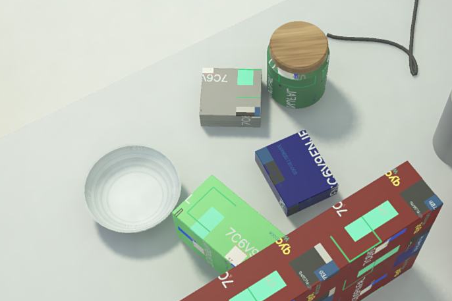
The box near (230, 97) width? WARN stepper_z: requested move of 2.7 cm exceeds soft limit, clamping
7.8 cm
